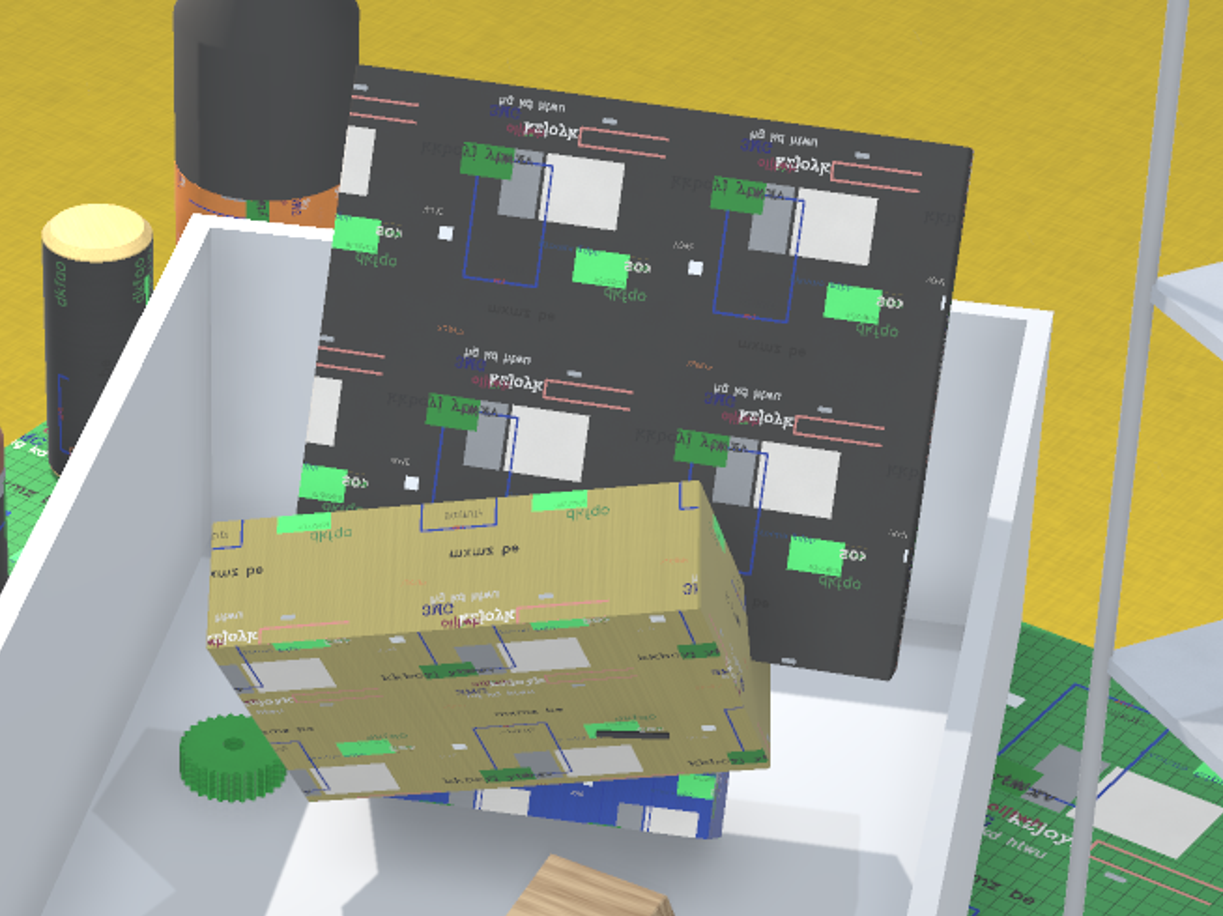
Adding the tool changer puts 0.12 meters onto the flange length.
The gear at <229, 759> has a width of 0.04 meters.
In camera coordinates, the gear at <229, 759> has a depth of 2.19 meters.
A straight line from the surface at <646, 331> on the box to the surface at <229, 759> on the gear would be 0.29 meters long.
